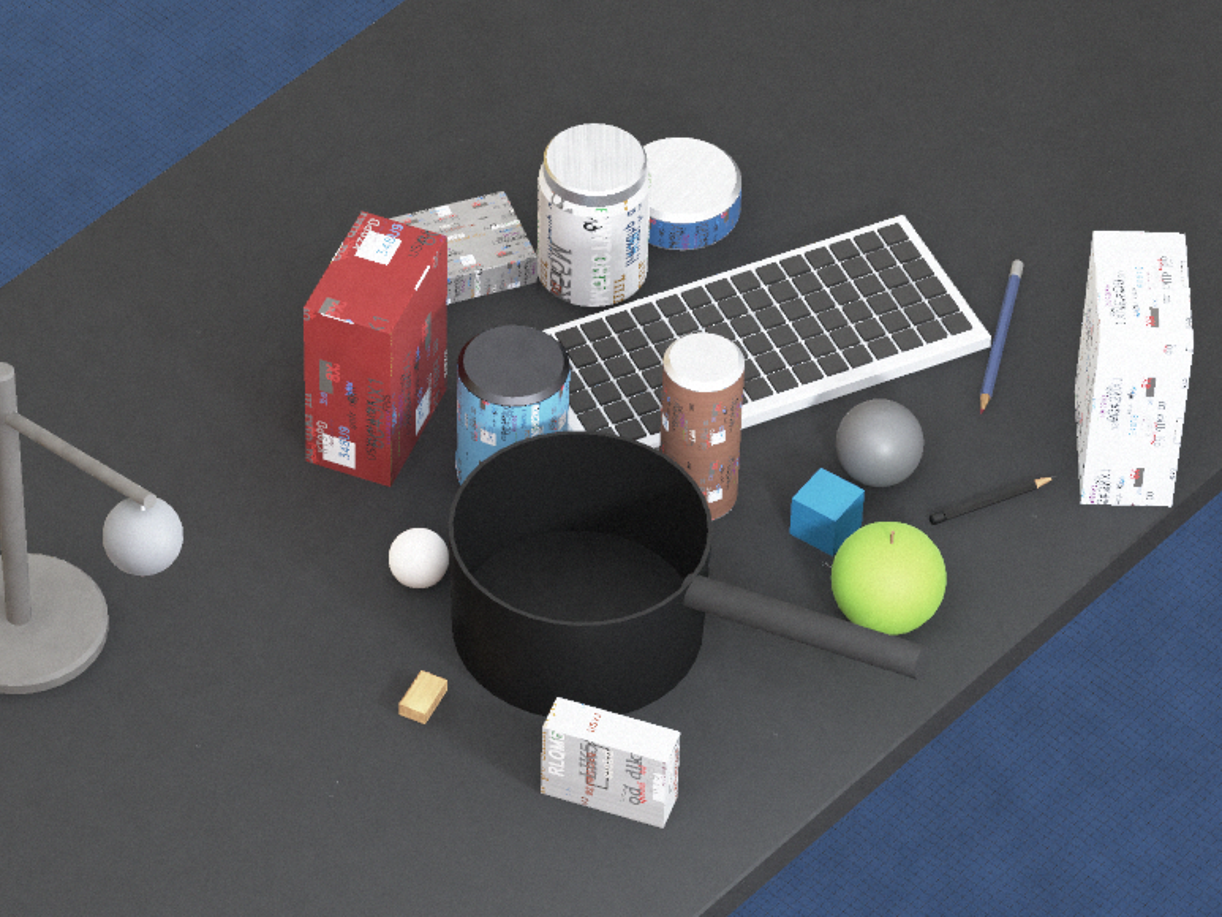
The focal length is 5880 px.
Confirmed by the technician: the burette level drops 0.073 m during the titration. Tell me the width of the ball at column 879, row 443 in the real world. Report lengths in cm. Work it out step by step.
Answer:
Distance from the camera ≈ 390.4 cm
Endpoints: (837, 442), (922, 442)
Size in pixels = 922 - 837 = 85 px
Physical size = distance from the camera · size in pixels / focal length = 390.4 · 85 / 5880 = 5.6 cm
